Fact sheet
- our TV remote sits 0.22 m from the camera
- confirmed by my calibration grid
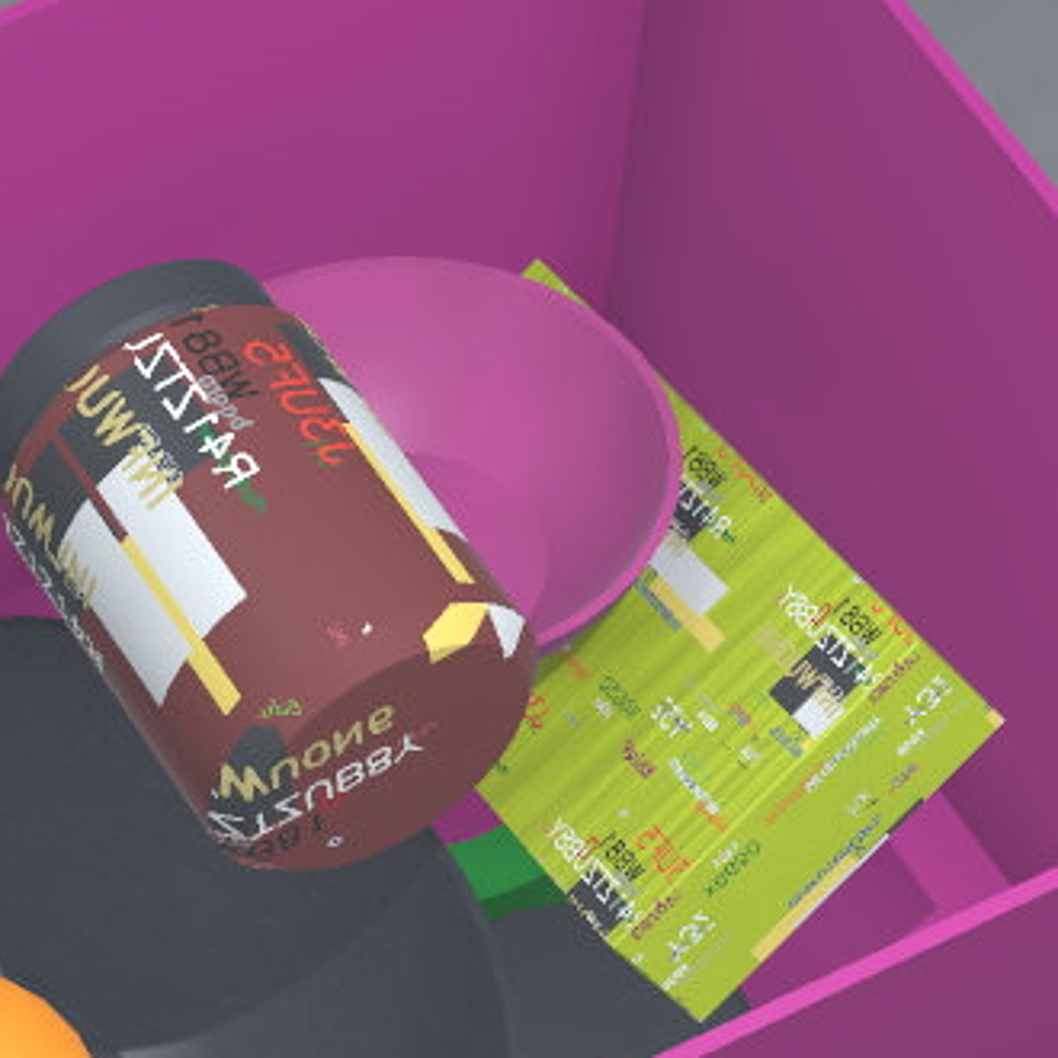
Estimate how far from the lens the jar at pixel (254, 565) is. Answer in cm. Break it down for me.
Physical size ≈ 7.9 cm
Edge pixels: (96, 668), (406, 457)
Apparent size = √((406 - 96)² + (668 - 457)²) = 375 px
Focal length ≈ 6140 px
Distance from the camera = focal length · physical size / apparent size = 6140 · 7.9 / 375 = 129.3 cm
